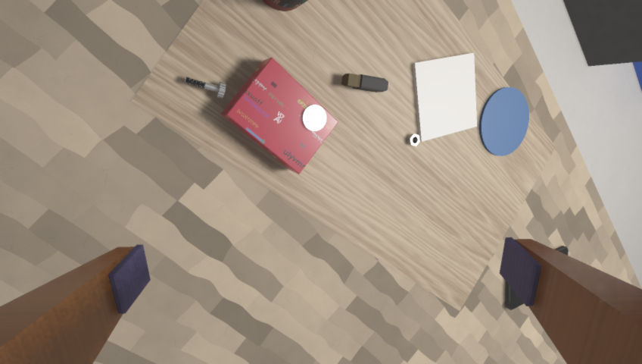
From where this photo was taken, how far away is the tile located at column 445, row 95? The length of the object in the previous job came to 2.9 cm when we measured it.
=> 43.8 cm.
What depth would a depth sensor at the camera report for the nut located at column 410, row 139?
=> 42.6 cm.
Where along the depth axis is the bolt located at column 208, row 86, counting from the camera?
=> 31.7 cm.
